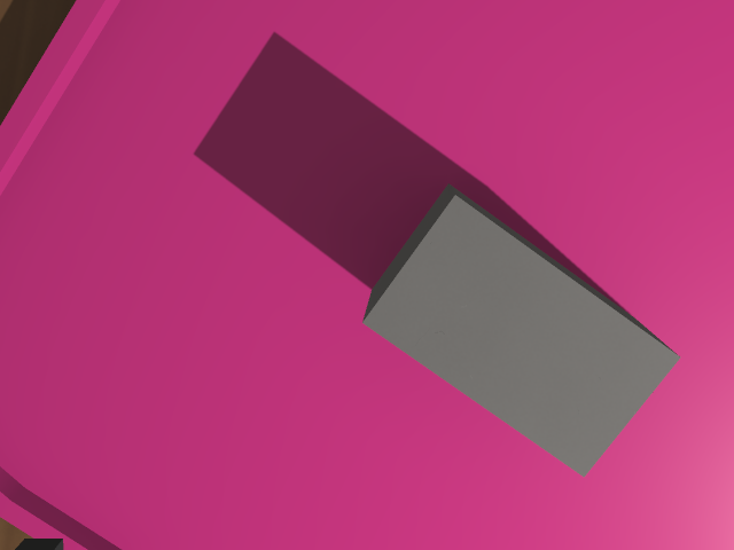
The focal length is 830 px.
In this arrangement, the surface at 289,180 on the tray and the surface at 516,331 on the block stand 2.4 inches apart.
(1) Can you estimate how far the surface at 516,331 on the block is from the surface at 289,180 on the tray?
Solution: 2.4 inches
